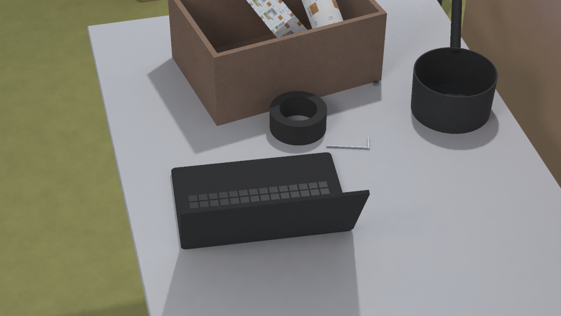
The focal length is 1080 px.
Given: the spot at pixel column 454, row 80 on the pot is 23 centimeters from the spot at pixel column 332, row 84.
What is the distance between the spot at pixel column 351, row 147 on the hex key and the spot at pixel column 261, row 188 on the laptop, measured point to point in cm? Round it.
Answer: 19 centimeters
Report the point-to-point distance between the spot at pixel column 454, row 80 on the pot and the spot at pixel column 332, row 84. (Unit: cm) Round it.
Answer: 23 centimeters
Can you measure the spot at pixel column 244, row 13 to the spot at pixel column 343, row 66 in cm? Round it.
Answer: 24 centimeters
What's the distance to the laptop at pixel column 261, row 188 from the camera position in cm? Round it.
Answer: 179 centimeters
